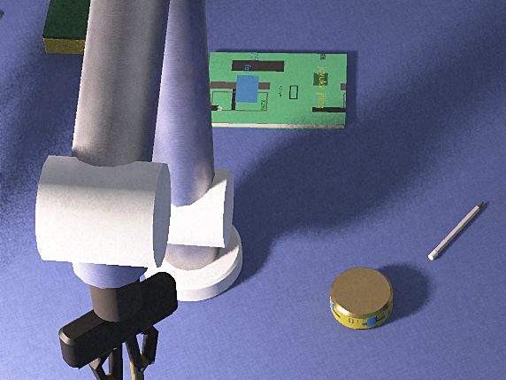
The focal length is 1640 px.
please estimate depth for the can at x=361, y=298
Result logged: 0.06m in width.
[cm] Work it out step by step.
Real span ≈ 6.0 cm (from the question)
Edge pixels: (330, 298), (392, 298)
Apparent span = 392 - 330 = 62 px
Depth = focal length × real span / apparent span = 1640 × 6.0 / 62 = 158.7 cm
